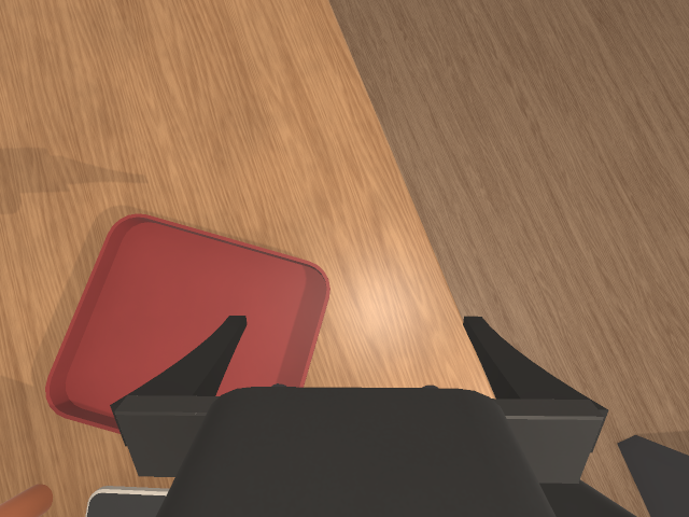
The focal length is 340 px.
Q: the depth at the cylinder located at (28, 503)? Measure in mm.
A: 246
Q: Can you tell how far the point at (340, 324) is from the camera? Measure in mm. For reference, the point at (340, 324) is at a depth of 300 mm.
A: 300
